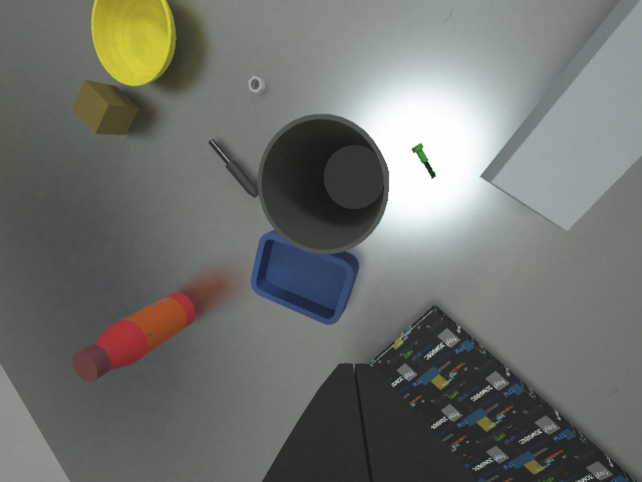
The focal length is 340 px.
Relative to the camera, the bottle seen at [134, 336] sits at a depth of 324 mm.
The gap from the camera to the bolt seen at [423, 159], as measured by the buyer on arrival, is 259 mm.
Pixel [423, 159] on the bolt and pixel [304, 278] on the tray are 150 mm apart.
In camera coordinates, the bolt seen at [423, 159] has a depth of 259 mm.
